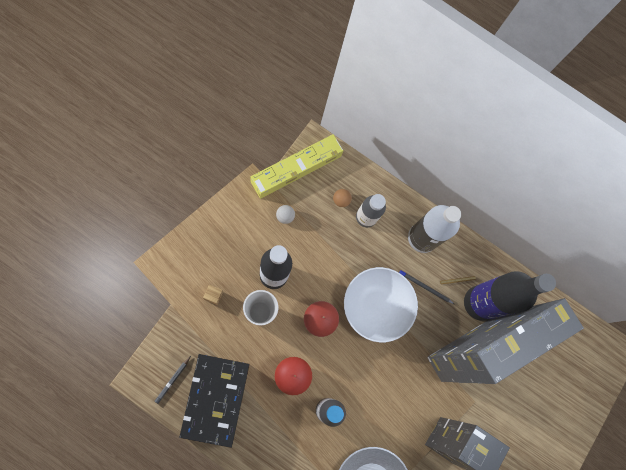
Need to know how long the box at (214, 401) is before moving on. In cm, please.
around 15.4 centimetres
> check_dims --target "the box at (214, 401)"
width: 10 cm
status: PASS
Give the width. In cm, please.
10 centimetres
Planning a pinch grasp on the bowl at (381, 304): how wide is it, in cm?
around 15.5 centimetres
